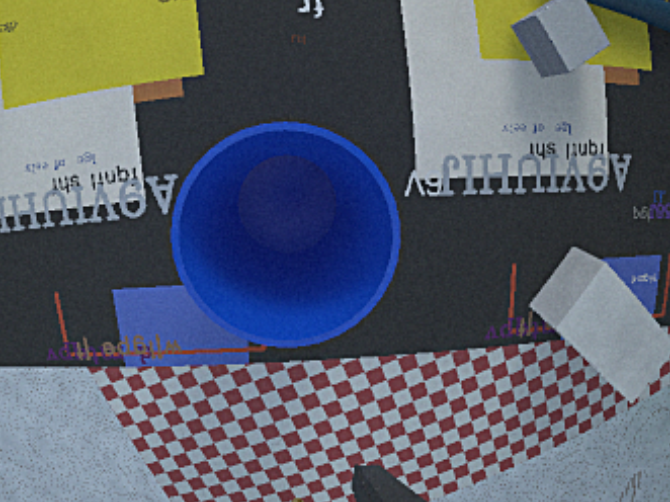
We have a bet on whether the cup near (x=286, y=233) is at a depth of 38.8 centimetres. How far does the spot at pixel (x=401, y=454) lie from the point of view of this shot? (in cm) 34 centimetres
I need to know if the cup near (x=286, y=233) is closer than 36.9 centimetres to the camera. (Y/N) Y
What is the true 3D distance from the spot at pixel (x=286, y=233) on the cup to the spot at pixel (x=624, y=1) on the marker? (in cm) 25.7 centimetres
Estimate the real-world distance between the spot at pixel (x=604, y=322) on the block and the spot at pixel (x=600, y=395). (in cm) 9.3 centimetres
